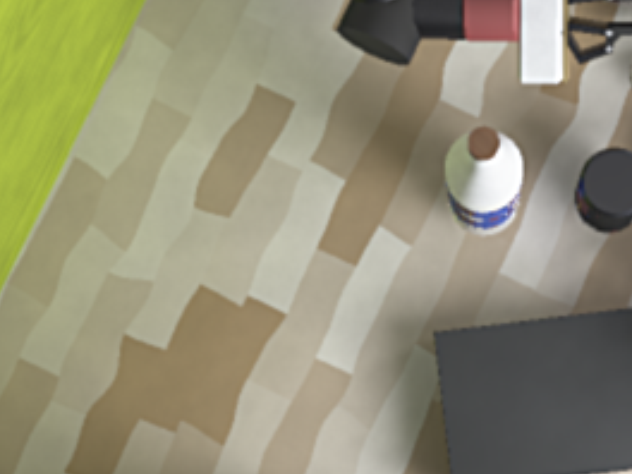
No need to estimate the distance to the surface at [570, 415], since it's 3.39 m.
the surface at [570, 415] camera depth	3.39 m
